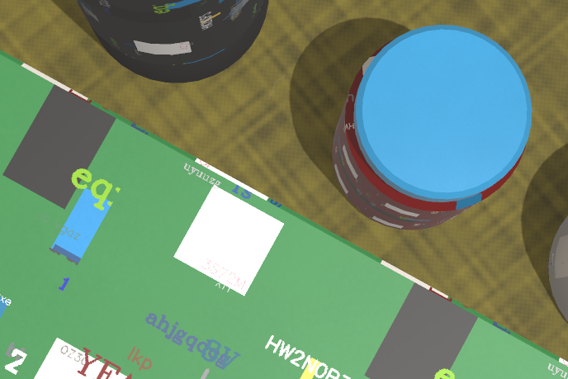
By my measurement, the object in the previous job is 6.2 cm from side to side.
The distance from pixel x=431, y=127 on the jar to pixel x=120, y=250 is 22.5 cm.
